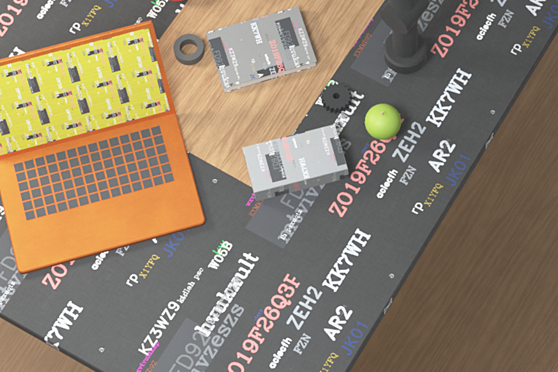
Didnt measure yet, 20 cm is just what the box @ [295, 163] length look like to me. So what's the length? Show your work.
Depth: about 356.4 cm
Edge pixels: (249, 174), (342, 150)
Size in the image = sqrt((342 - 249)^2 + (174 - 150)^2) = 96 px
Focal length: about 2050 px
Real size = depth * size in the image / focal length = 356.4 * 96 / 2050 = 16.7 cm
